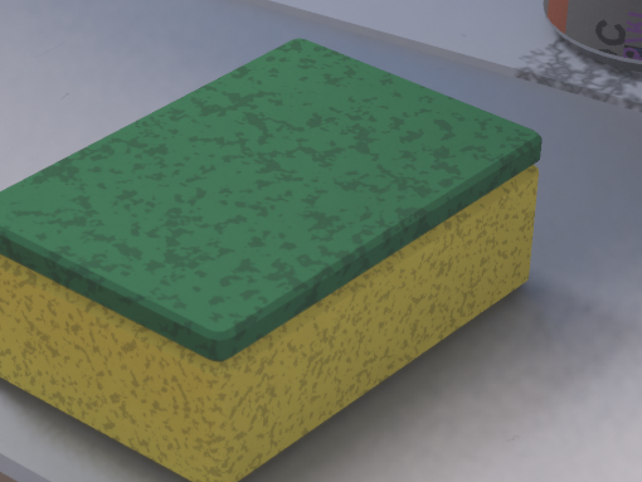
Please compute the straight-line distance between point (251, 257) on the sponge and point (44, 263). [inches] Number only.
1.4
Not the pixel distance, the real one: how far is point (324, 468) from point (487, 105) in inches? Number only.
5.6
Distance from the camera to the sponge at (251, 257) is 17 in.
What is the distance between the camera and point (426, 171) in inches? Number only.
18.1
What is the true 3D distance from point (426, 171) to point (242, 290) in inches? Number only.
2.2
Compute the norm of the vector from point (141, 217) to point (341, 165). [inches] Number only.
1.7
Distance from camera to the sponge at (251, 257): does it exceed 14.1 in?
Yep.
